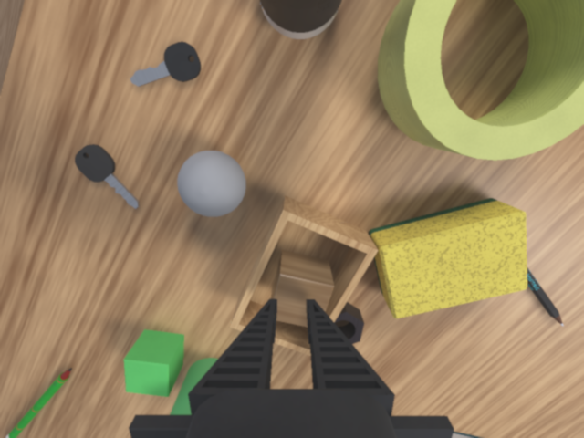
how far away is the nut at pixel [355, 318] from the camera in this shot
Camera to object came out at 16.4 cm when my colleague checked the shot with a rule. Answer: 16.4 cm
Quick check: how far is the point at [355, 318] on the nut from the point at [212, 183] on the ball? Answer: About 11 cm
